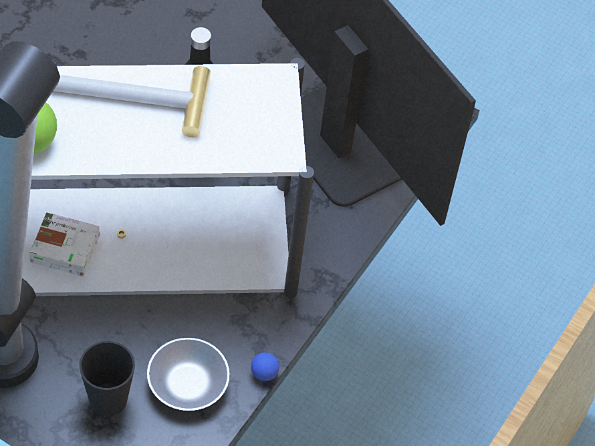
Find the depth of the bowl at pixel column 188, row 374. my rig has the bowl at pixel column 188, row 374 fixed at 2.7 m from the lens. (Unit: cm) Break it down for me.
Depth ≈ 270.0 cm (as stated)
There's nothing to calculate: the depth is 270.0 cm.
